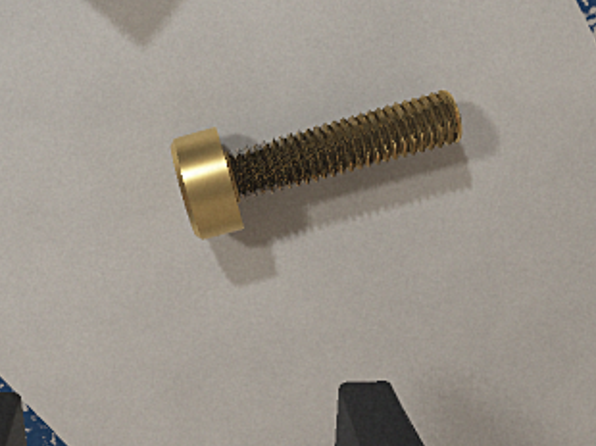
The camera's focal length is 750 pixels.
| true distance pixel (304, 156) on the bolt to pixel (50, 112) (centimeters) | 7.5 |
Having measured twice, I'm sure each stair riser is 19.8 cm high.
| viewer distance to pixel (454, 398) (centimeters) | 27.5 |
